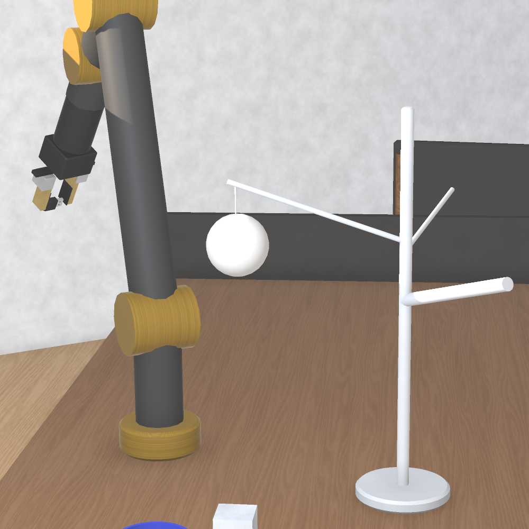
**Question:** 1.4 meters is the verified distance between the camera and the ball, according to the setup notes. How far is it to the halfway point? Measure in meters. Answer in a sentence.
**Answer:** That comes to 0.7 meters.

